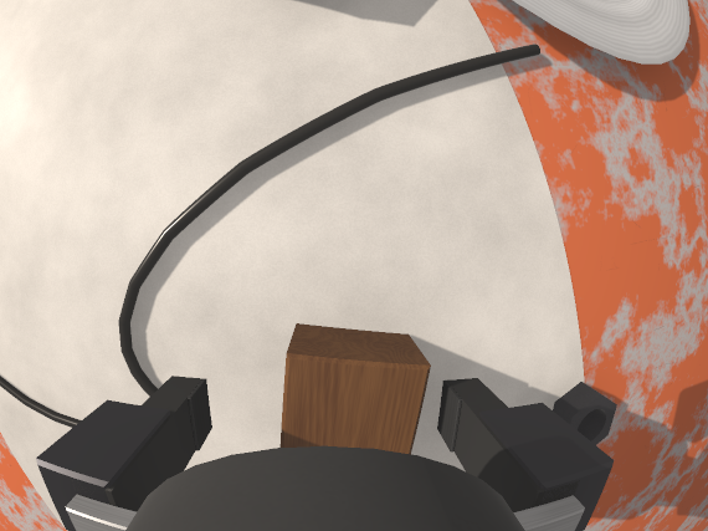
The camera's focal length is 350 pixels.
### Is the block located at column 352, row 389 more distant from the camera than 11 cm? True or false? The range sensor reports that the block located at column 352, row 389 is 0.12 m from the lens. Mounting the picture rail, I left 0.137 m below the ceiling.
true

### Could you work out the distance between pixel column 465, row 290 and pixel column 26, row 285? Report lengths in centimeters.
24.5 cm

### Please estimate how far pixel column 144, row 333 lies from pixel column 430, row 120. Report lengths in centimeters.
17.3 cm

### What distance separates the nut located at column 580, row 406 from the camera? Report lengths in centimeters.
15.7 cm

